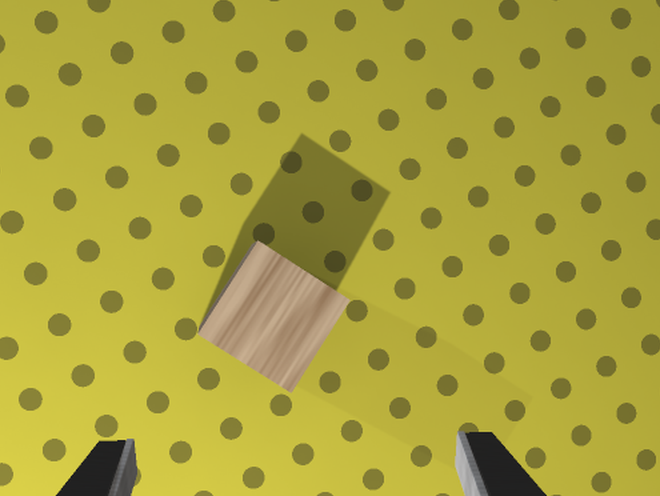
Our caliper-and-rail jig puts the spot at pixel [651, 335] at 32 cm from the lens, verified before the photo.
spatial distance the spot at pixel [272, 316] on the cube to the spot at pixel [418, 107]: 10 cm
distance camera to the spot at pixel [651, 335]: 32 cm
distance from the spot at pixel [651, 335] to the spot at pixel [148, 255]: 20 cm
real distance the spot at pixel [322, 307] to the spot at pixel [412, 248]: 6 cm
